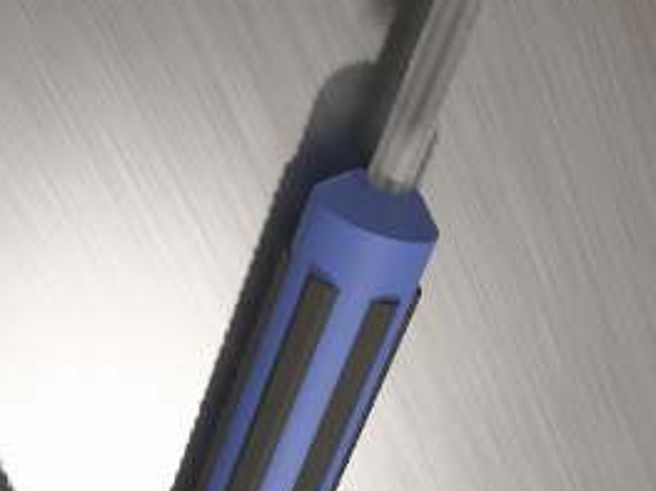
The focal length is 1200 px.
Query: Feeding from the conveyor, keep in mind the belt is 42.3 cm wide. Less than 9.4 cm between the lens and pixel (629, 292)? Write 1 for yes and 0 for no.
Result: 0
